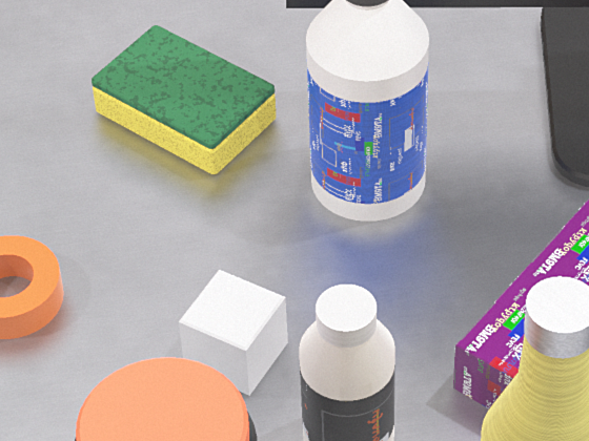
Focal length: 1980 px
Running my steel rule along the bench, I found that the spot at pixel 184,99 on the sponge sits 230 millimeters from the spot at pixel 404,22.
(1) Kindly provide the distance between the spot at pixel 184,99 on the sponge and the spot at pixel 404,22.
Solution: 230 millimeters
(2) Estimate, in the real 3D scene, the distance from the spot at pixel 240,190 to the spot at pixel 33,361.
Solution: Approximately 223 millimeters
